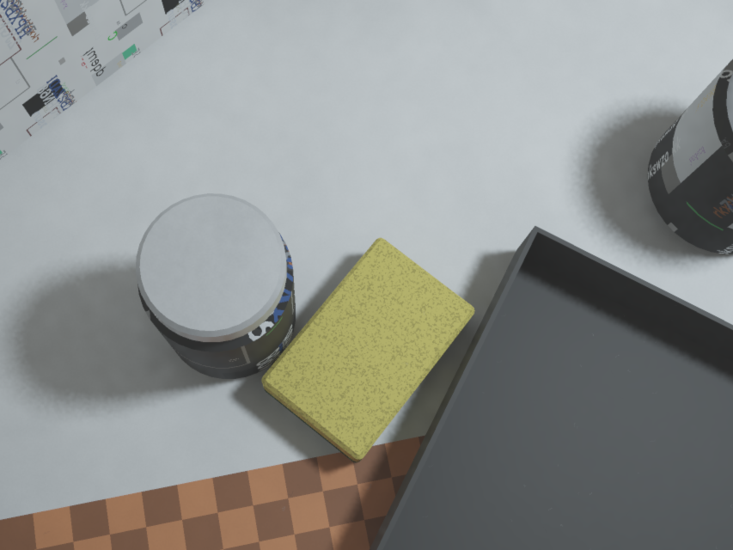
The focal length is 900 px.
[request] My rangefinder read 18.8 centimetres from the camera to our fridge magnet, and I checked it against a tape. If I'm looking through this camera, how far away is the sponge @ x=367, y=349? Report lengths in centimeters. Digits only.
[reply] 42.2
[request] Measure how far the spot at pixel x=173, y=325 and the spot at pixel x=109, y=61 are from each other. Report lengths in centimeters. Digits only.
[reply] 18.8
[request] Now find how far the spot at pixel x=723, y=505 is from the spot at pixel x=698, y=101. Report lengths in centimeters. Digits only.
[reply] 19.5
